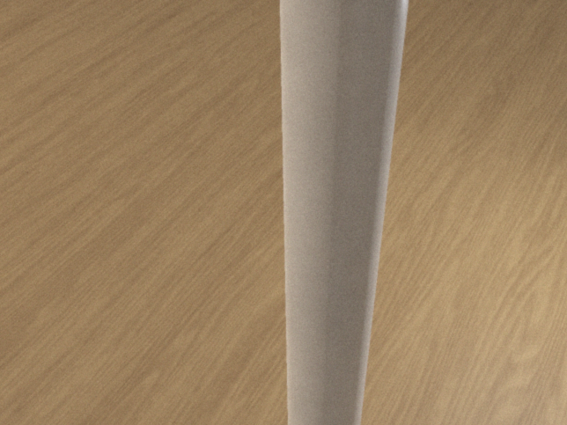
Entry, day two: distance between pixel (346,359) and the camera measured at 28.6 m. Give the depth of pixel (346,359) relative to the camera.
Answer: Roughly 28.6 cm. The 28.6 m figure must have the wrong number or unit.
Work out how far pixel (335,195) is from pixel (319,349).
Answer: Around 8.9 cm.
